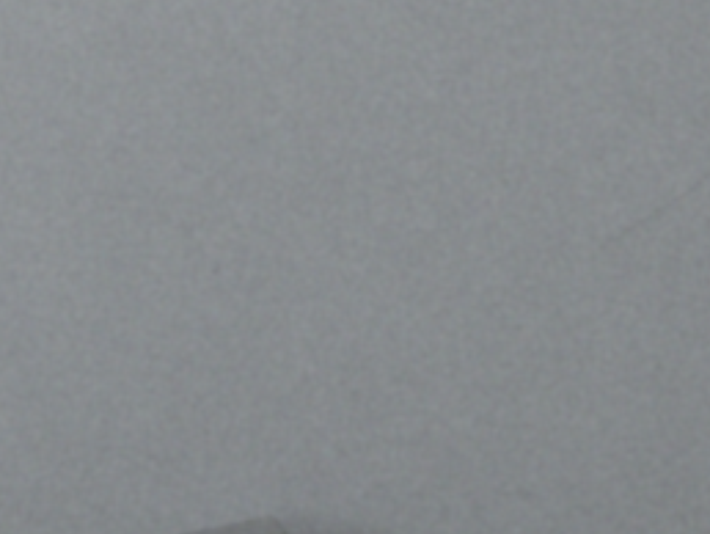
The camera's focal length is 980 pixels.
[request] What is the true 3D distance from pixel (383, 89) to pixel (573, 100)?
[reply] 3.1 centimeters
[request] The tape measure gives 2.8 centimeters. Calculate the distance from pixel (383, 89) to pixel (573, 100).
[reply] 2.8 centimeters
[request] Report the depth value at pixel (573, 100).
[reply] 14.8 centimeters
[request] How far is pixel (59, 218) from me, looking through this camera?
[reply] 13.4 centimeters
